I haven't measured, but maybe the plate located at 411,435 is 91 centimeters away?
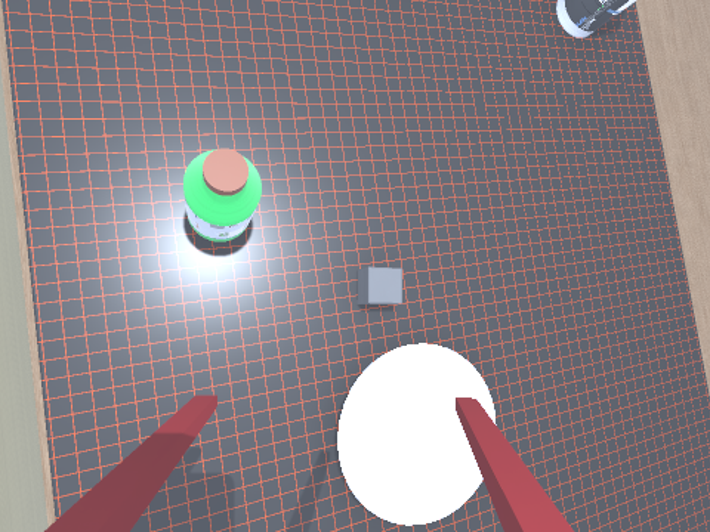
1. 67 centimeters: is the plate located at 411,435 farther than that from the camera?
no
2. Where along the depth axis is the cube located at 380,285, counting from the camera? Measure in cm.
45 centimeters
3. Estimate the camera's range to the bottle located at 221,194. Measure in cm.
32 centimeters
